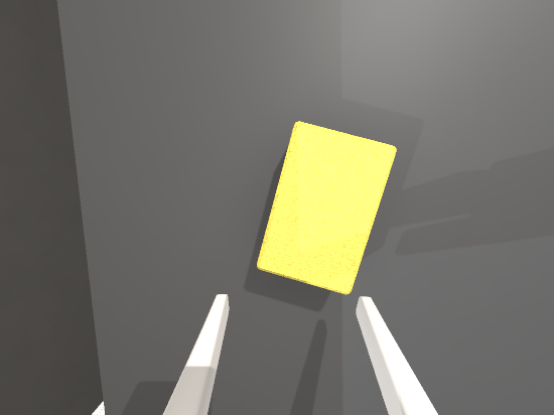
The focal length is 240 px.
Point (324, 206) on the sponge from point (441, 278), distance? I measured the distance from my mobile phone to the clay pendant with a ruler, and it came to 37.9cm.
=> 10.2cm
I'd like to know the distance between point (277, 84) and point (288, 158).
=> 6cm
